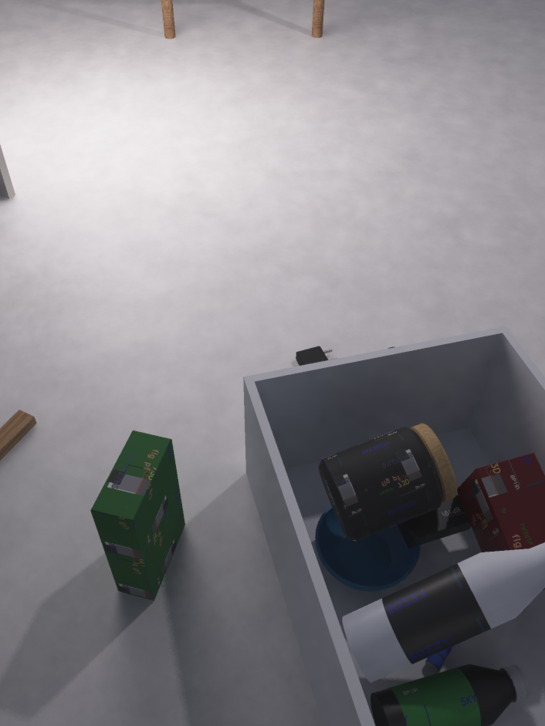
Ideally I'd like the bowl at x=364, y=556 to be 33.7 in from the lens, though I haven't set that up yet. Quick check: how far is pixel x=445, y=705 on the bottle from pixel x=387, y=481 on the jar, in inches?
7.8 in
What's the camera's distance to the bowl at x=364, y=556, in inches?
28.7 in
